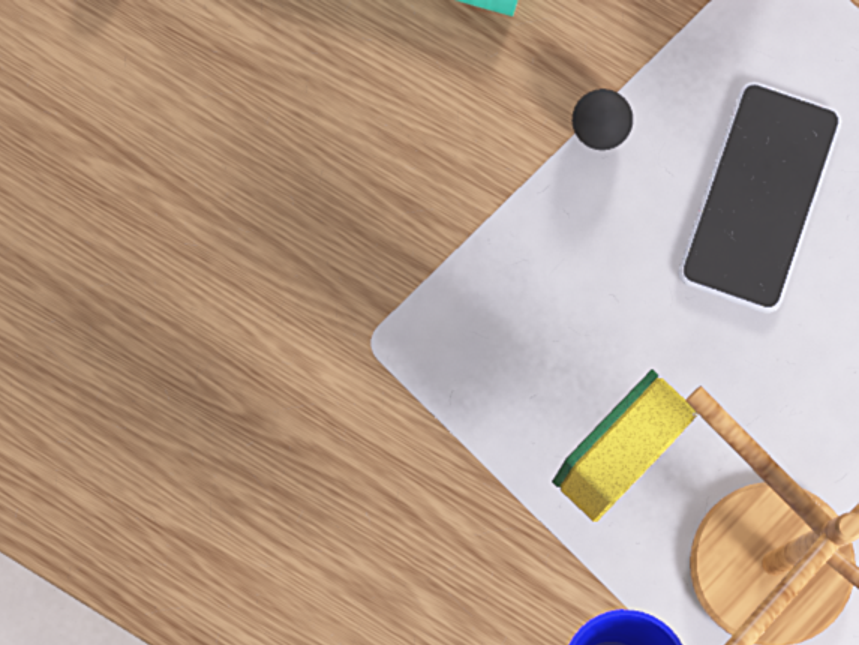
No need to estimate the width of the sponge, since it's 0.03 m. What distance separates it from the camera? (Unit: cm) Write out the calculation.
True span = 3.0 cm, as given
Opposite edges: (600, 423), (647, 468)
Apparent span = sqrt((647 - 600)^2 + (468 - 423)^2) = 65 px
Focal length: about 2310 px
Depth = focal length * true span / apparent span = 2310 * 3.0 / 65 = 106.6 cm
